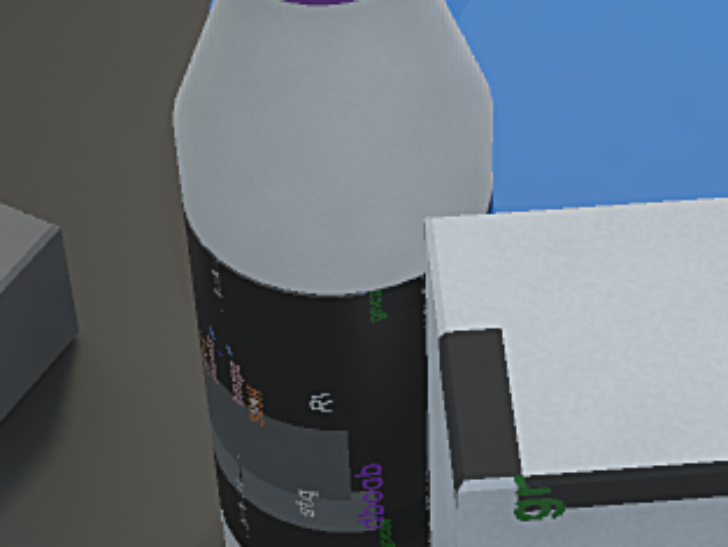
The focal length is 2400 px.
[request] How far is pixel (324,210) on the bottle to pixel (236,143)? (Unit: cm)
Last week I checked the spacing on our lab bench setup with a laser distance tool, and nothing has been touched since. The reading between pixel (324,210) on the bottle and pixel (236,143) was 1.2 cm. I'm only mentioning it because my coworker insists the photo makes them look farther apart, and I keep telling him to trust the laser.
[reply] Between pixel (324,210) on the bottle and pixel (236,143), the distance is 1.2 cm.
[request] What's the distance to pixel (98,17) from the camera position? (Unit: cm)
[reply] The camera sees pixel (98,17) at a depth of 40.6 cm.
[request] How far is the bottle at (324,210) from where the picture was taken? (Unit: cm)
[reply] In camera coordinates, the bottle at (324,210) has a depth of 26 cm.
